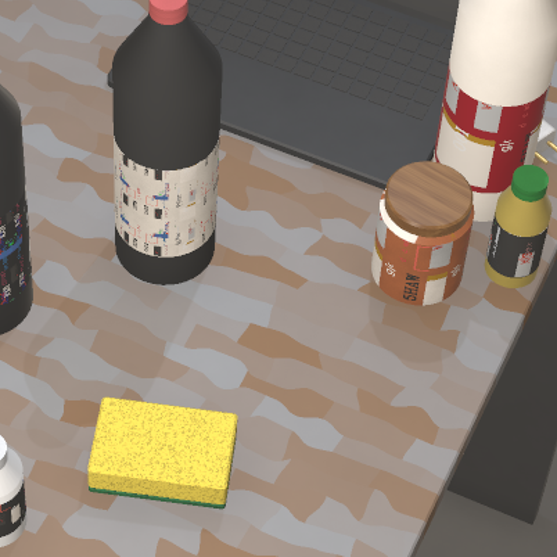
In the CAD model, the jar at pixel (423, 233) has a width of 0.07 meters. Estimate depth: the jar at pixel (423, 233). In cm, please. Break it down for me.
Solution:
True size: about 7.0 cm (your figure)
Endpoints: (377, 225), (469, 241)
Size in the image = sqrt((469 - 377)^2 + (241 - 225)^2) = 93 px
Focal length: about 2110 px
Distance from the camera = focal length * true size / size in the image = 2110 * 7.0 / 93 = 158.8 cm
